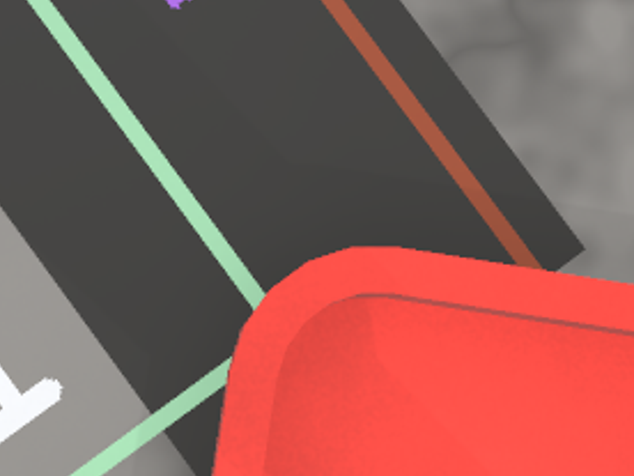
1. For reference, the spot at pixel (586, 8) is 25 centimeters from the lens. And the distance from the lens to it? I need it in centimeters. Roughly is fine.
Relative to the camera, the spot at pixel (586, 8) sits at a depth of 25 centimeters.
